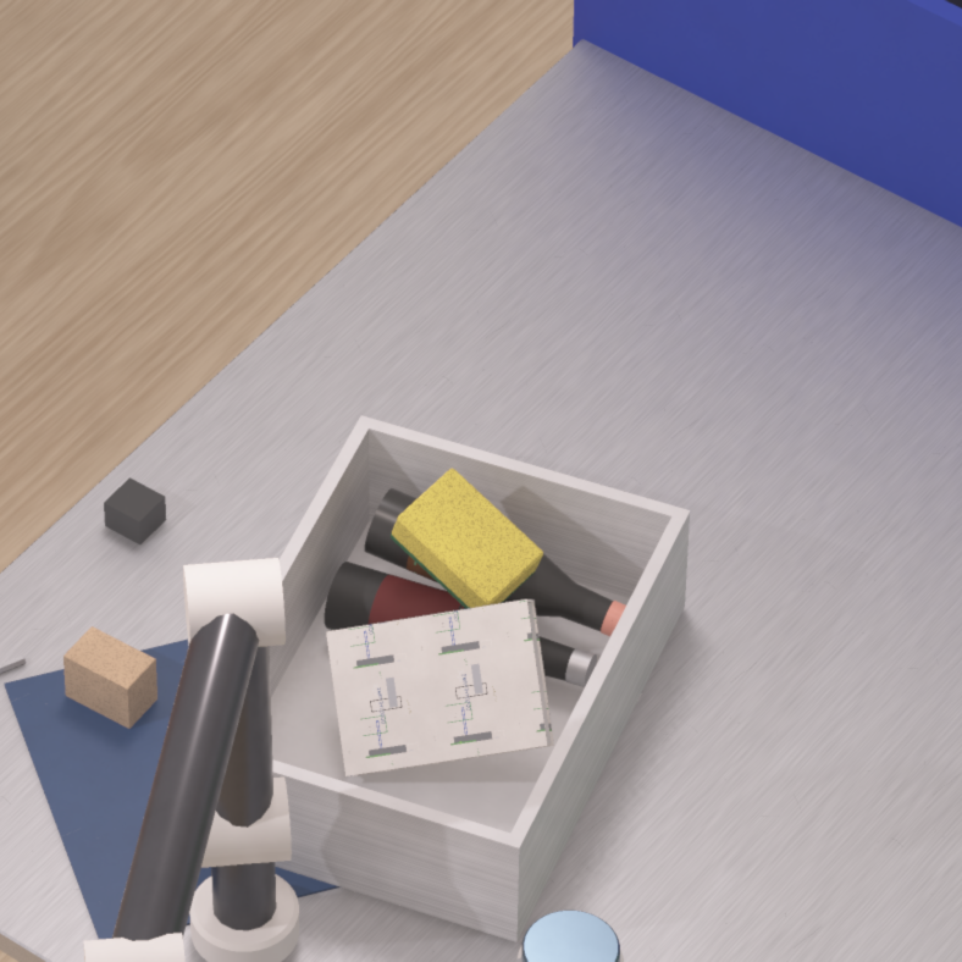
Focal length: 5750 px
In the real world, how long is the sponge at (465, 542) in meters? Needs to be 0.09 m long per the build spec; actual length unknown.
0.11
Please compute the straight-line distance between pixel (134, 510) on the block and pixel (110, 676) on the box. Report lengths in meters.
0.22
